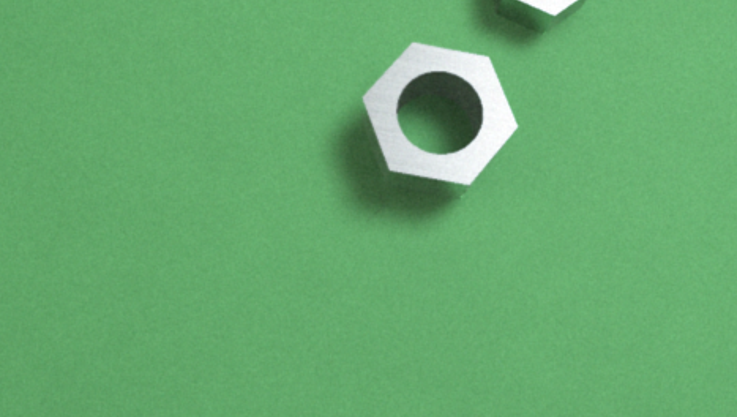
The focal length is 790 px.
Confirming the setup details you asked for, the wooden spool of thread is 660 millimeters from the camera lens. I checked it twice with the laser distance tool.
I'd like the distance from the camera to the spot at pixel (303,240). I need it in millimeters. 155 millimeters
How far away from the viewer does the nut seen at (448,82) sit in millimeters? 154 millimeters
